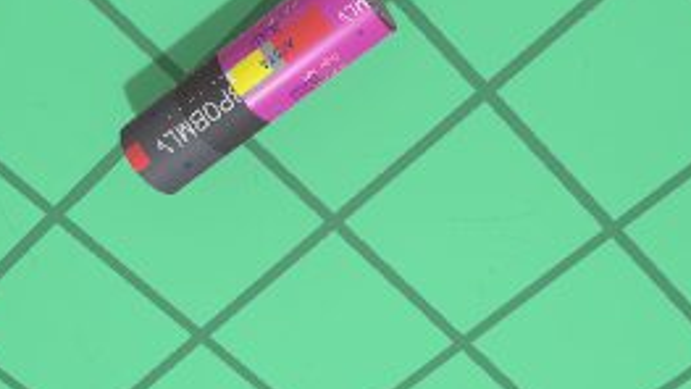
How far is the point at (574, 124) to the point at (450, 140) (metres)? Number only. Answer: 0.032
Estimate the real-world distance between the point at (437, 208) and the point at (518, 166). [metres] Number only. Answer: 0.024
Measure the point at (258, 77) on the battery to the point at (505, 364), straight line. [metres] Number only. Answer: 0.117
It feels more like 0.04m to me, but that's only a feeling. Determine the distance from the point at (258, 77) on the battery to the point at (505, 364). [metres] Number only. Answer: 0.117
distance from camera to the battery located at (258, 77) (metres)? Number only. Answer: 0.206
